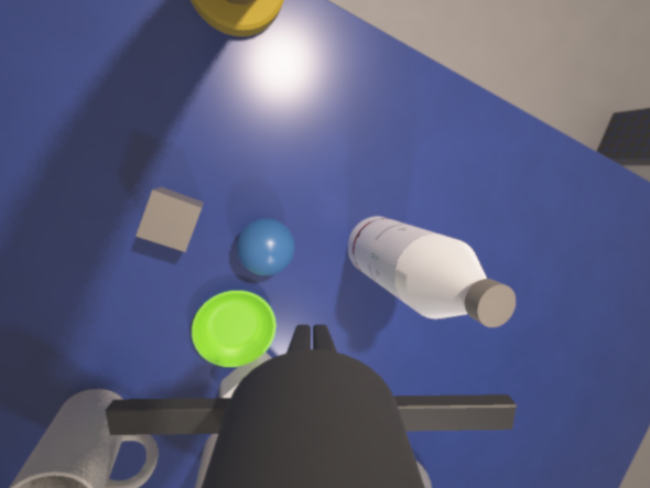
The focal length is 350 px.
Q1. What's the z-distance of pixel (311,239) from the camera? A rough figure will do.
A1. 39 centimetres, roughly.

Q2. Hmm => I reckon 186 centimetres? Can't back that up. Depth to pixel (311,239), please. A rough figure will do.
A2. Pixel (311,239) sits about 39 centimetres away.

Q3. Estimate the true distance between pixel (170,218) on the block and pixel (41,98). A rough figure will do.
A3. About 15 centimetres, straight-line.

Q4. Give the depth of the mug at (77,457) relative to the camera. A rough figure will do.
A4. It's roughly 28 centimetres from the lens.

